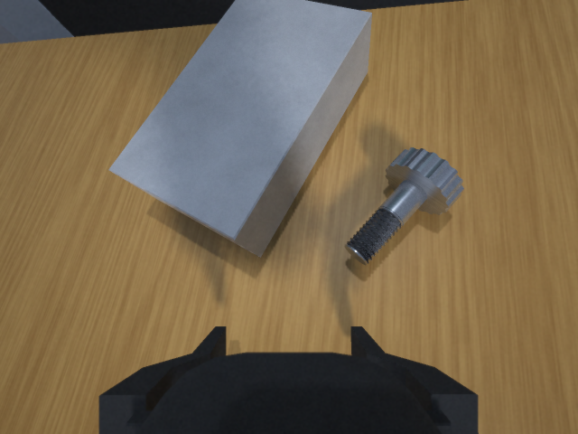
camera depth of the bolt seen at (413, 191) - 6 inches
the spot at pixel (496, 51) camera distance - 8 inches
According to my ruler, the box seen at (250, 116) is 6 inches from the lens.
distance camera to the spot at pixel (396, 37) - 8 inches
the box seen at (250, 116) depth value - 6 inches
